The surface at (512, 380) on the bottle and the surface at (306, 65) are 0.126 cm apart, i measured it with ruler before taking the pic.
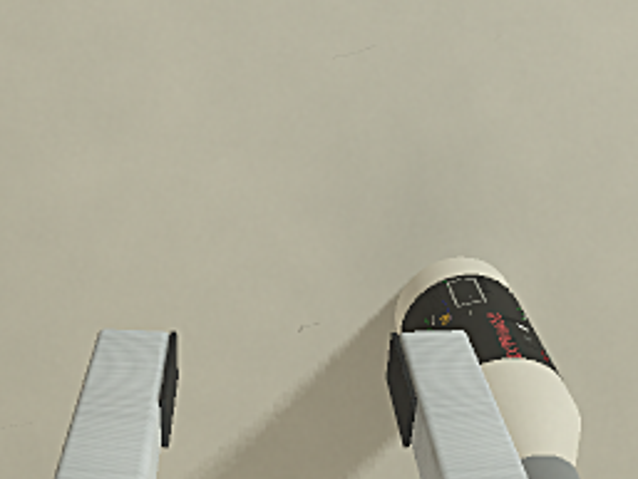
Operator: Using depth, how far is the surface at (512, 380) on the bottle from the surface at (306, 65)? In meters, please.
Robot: Roughly 0.126 m. The 0.126 cm figure must have the wrong number or unit.
